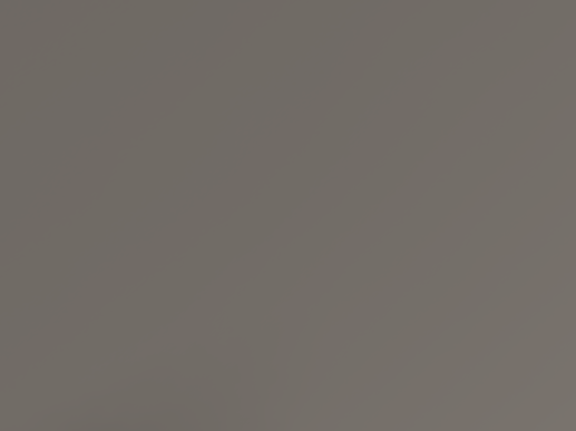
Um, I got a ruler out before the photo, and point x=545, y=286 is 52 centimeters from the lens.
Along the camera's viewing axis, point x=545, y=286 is 52 centimeters out.
